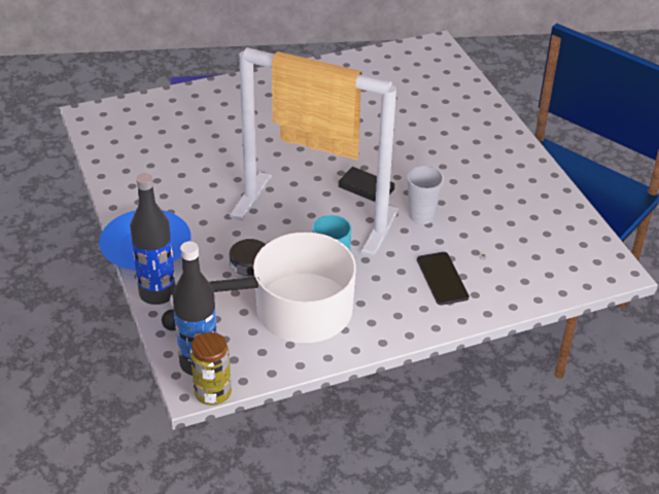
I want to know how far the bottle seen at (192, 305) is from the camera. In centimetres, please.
210 centimetres

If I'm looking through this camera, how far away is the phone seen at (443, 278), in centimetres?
243 centimetres

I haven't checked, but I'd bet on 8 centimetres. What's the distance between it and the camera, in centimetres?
243 centimetres

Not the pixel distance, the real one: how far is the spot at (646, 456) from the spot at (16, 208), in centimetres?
217 centimetres

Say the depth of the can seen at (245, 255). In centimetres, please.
243 centimetres

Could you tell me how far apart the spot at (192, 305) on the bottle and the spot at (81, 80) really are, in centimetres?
259 centimetres

